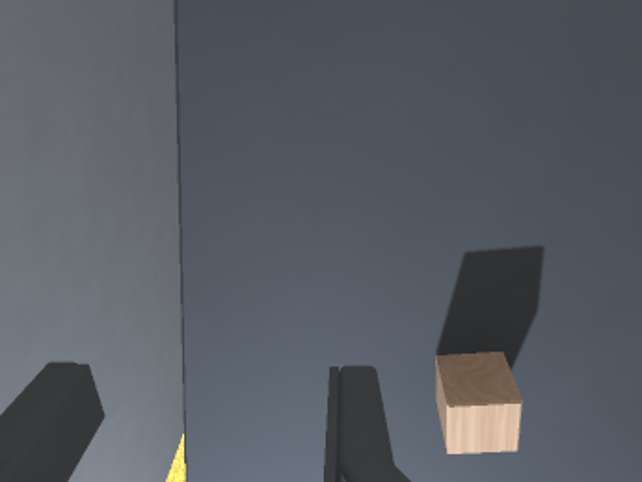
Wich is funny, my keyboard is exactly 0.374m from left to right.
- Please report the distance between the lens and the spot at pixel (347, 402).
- around 0.094m
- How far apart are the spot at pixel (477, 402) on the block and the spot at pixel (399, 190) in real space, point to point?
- around 0.109m
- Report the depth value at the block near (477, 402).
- around 0.231m
